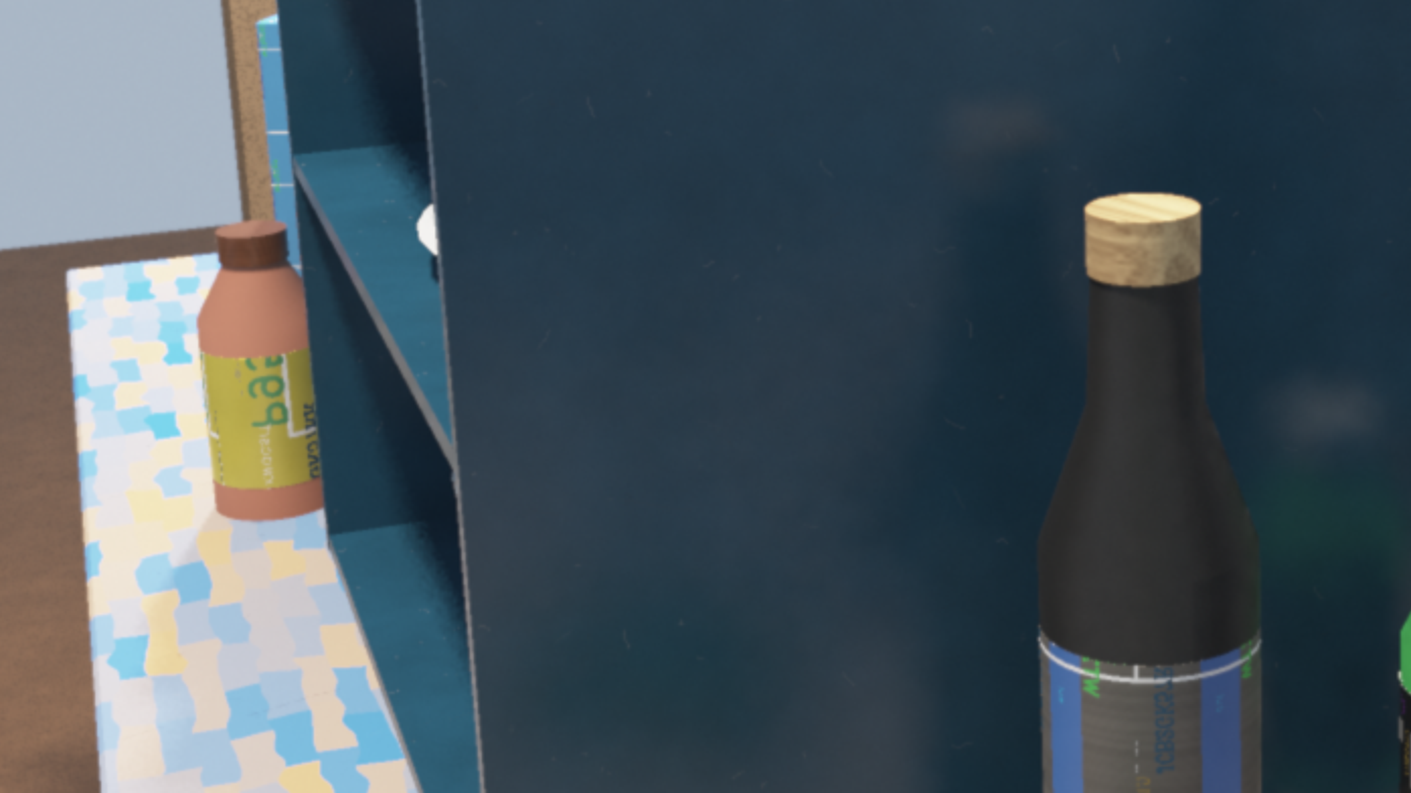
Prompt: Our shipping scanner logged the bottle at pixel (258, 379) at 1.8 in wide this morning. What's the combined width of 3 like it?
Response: 5.4 in

